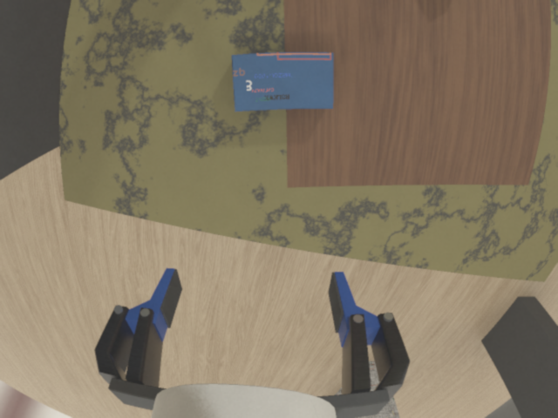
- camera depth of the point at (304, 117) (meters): 0.243
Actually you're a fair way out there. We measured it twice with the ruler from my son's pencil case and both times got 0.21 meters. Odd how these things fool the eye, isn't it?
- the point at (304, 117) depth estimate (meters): 0.21
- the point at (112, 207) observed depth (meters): 0.241
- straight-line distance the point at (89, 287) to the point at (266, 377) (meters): 0.983
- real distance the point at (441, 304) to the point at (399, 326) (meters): 0.22
